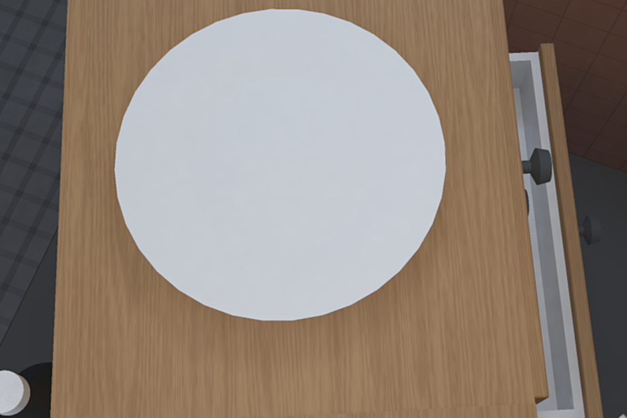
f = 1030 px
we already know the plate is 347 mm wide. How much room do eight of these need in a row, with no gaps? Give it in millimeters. That comes to 2776 mm.
